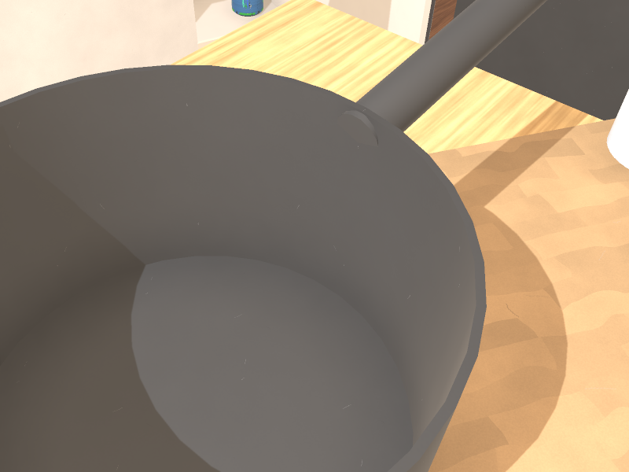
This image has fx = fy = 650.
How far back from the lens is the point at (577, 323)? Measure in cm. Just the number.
33
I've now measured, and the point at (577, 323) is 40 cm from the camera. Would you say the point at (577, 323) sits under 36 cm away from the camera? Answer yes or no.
No.
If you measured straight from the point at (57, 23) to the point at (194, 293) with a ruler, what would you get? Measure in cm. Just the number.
44
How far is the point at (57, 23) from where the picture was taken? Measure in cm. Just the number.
69
